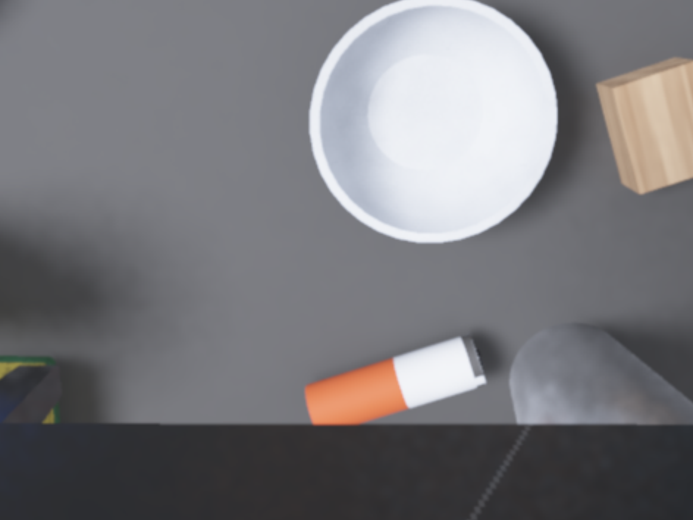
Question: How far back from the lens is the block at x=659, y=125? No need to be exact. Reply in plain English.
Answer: 0.29 meters from the camera.

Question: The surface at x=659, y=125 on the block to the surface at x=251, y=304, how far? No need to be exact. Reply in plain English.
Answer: Looks like 0.17 meters.

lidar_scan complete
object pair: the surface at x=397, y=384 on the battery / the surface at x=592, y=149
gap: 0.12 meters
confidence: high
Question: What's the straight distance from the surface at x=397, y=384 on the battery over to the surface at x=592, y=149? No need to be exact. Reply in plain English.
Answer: I get 0.12 meters.

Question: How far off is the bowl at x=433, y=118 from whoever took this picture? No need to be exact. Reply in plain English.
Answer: It's 0.31 meters away.

